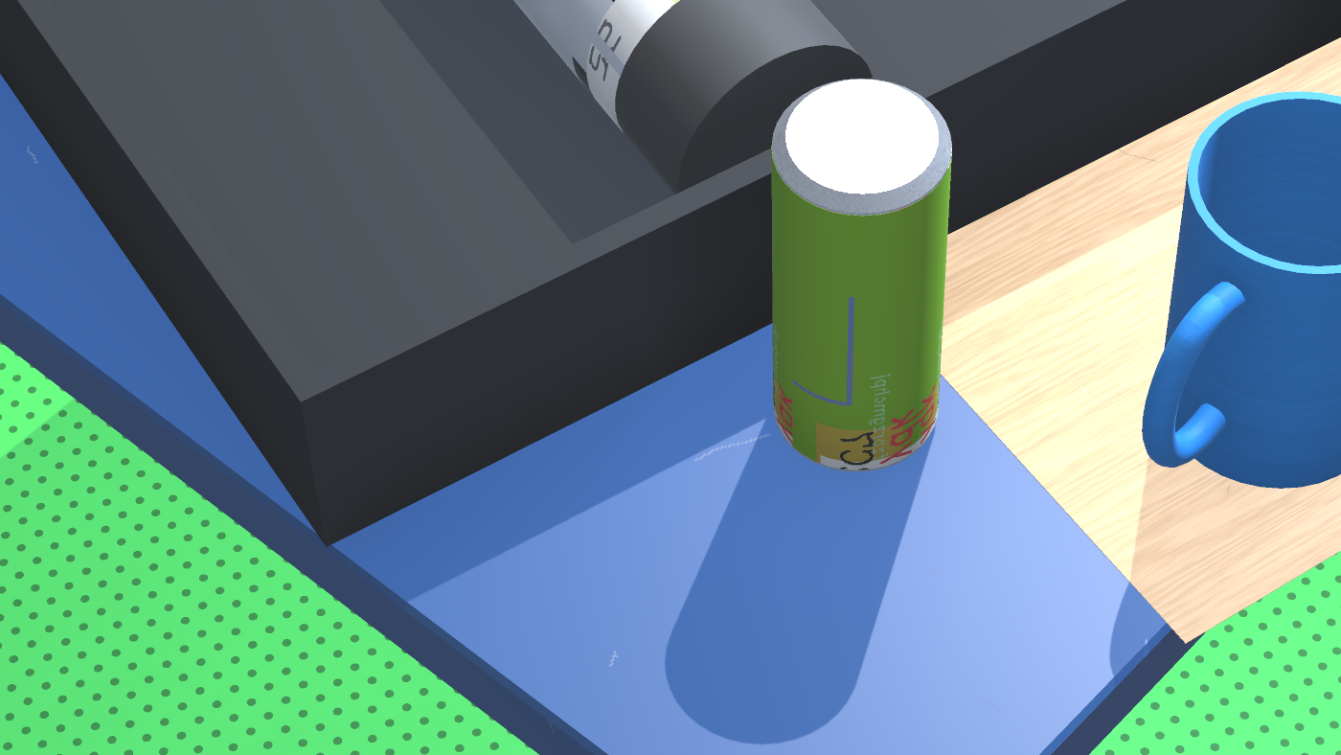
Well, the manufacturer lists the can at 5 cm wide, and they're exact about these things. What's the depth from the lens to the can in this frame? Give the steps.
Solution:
Actual size = 5.0 cm, as given
Edge pixels: (772, 274), (944, 274)
Apparent size = 944 - 772 = 172 px
Focal length: about 3620 px
Depth = focal length * actual size / apparent size = 3620 * 5.0 / 172 = 105.2 cm
